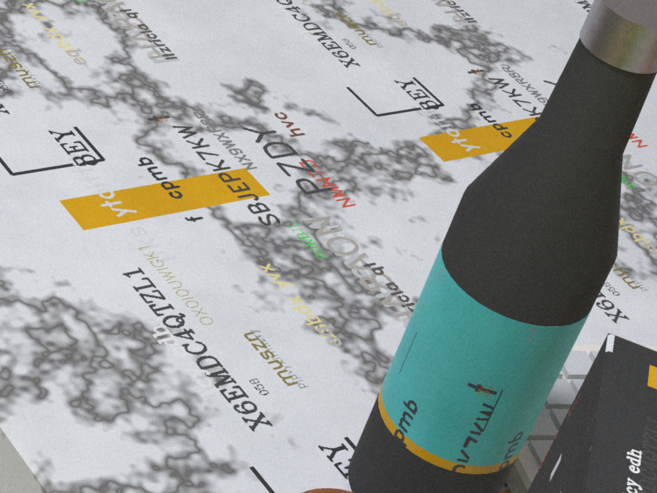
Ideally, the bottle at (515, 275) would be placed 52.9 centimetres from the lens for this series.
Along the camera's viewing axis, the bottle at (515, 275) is 60.9 centimetres out.
